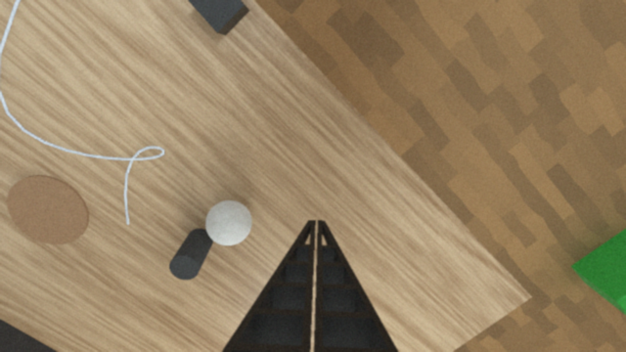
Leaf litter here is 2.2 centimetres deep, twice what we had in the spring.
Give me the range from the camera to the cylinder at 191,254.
38.5 centimetres

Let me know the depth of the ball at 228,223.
38.1 centimetres

